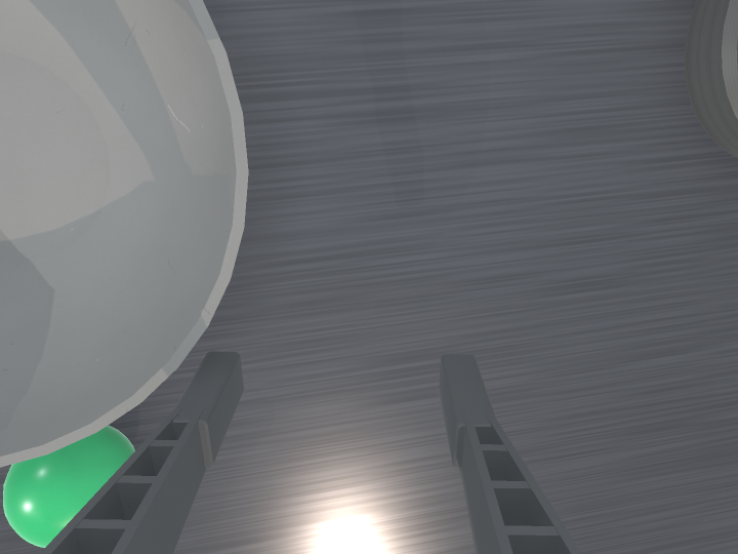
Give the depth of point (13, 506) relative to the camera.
Roughly 15 centimeters
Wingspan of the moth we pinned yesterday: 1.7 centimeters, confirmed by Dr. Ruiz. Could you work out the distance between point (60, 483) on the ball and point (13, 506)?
Roughly 1.5 centimeters
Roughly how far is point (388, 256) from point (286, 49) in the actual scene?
Roughly 8 centimeters
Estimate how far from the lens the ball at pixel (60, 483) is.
Roughly 15.1 centimeters
